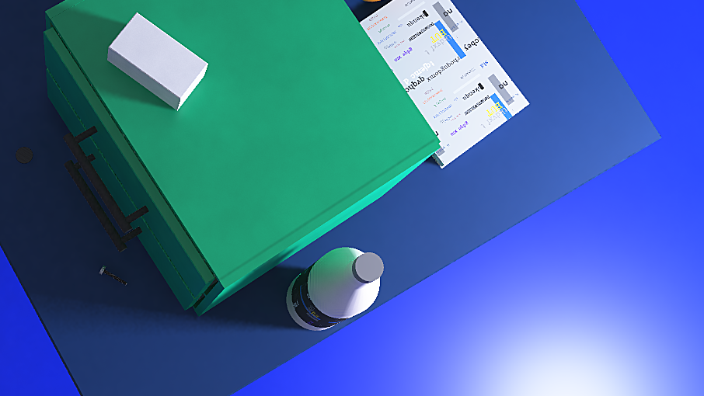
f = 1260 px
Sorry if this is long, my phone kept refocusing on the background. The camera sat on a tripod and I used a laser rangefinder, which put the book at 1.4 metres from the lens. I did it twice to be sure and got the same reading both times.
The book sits 1.4 metres from the camera.
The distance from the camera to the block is 1.07 metres.
